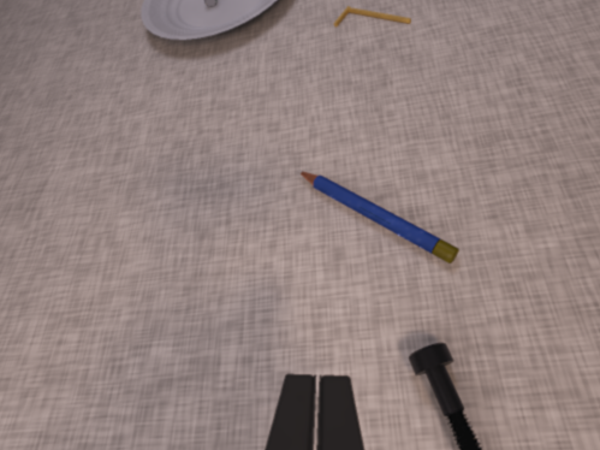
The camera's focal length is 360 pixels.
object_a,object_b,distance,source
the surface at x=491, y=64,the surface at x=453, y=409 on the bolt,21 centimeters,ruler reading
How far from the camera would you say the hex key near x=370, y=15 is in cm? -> 28.1 centimeters
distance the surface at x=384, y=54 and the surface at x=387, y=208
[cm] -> 12.9 centimeters
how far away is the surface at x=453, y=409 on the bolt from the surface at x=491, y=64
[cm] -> 21 centimeters
